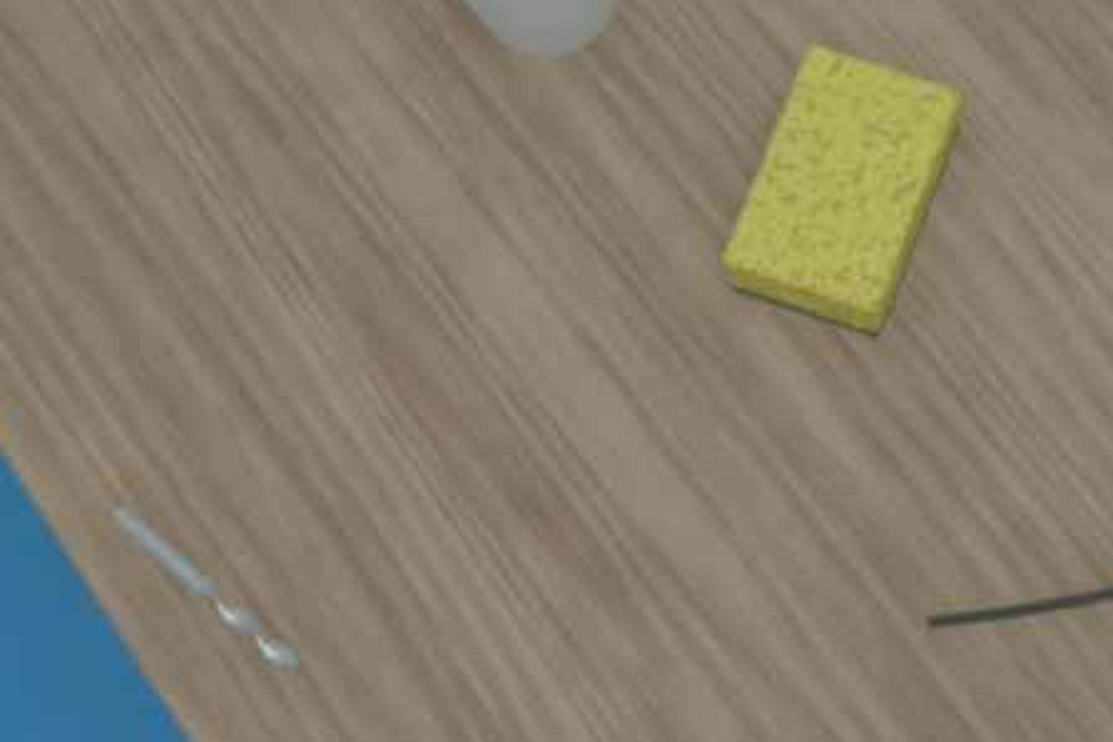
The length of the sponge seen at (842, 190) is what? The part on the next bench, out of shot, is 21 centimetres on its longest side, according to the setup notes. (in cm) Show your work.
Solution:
Distance from the camera: about 104.8 cm
Endpoints: (795, 311), (888, 71)
Span in pixels = sqrt((888 - 795)^2 + (311 - 71)^2) = 257 px
Focal length: about 2580 px
Physical span = distance from the camera * span in pixels / focal length = 104.8 * 257 / 2580 = 10.4 cm
